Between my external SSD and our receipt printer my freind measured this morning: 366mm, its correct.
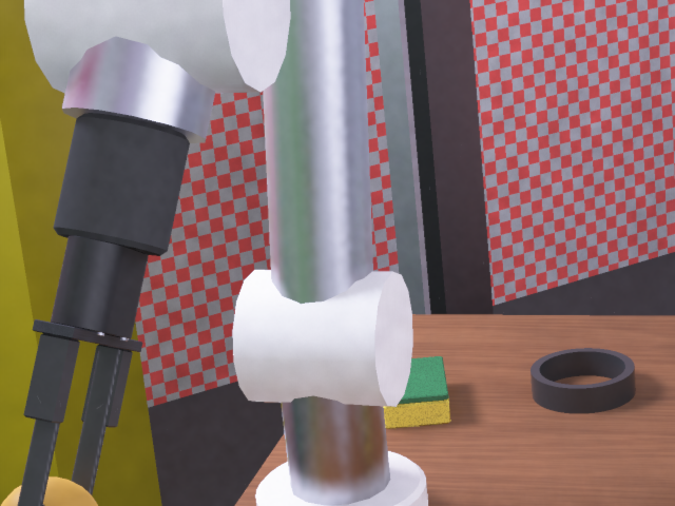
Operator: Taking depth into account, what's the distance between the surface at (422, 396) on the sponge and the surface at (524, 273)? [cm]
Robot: Roughly 288.3 centimetres.
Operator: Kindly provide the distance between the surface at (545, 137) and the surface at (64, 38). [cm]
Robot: Just about 348.1 centimetres.
